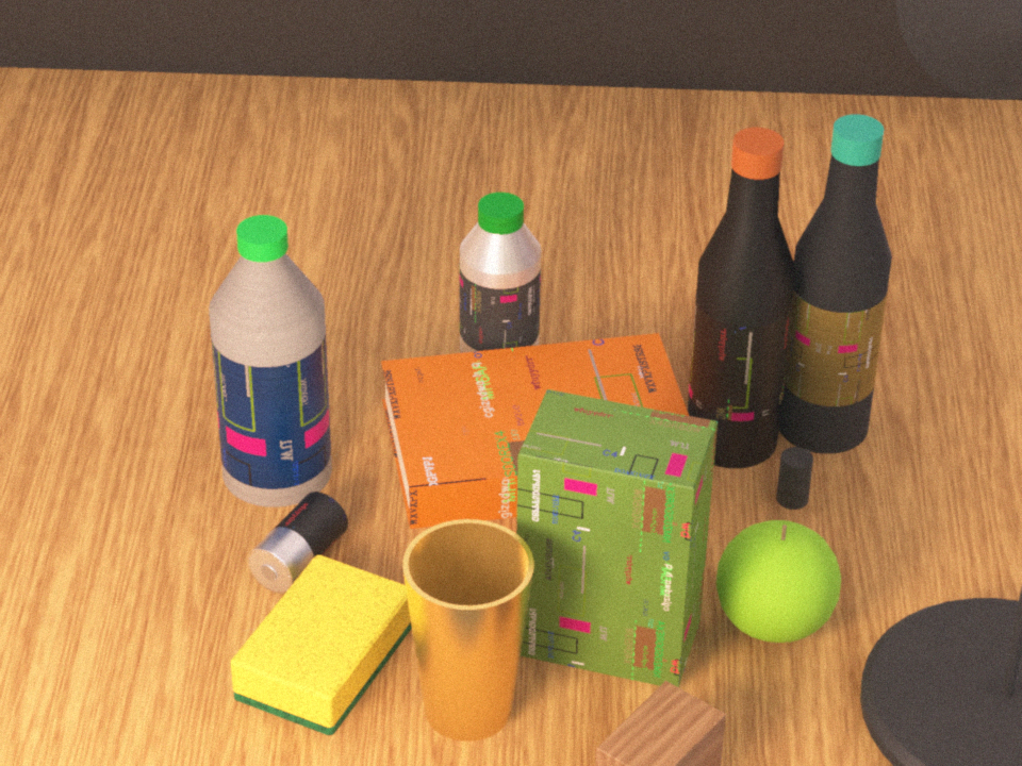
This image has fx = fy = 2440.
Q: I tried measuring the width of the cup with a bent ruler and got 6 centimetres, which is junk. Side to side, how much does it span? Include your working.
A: Depth ≈ 133.3 cm
Opposite edges: (413, 638), (525, 621)
Span in pixels = √((525 - 413)² + (638 - 621)²) = 113 px
Physical span = depth × span in pixels / focal length = 133.3 × 113 / 2440 = 6.2 cm
